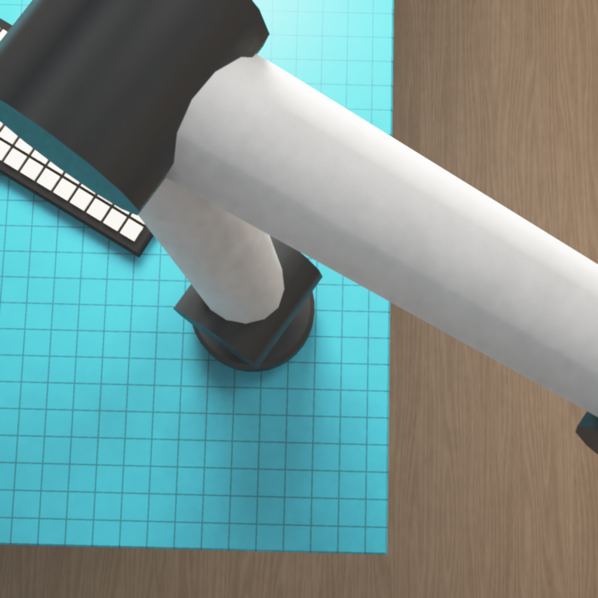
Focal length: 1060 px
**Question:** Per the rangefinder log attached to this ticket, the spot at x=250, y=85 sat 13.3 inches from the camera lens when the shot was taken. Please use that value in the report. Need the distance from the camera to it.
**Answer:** 13.3 inches.

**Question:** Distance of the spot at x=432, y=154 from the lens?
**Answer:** Approx. 58.5 inches.

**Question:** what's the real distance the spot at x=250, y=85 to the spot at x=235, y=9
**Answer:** Approx. 0.9 inches.

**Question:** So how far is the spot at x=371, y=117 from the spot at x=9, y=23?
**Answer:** Approx. 11.3 inches.

